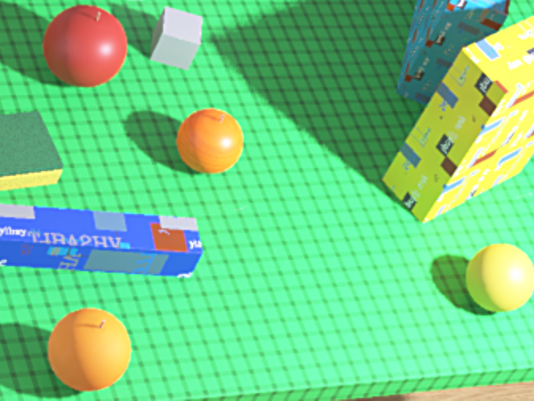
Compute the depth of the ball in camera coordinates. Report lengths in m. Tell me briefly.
Maybe 2.08 meters.
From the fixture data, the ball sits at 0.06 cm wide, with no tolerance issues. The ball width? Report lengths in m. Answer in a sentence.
0.06 cm can't be right. It looks like about 0.06 meters.
